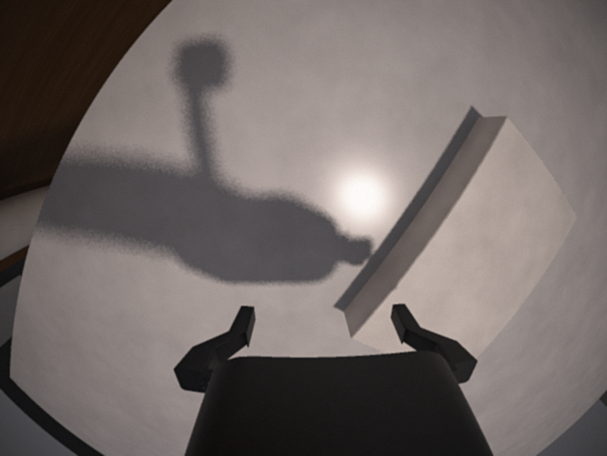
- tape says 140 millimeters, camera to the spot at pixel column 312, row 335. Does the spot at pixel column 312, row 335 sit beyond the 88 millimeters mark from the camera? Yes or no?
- Yes
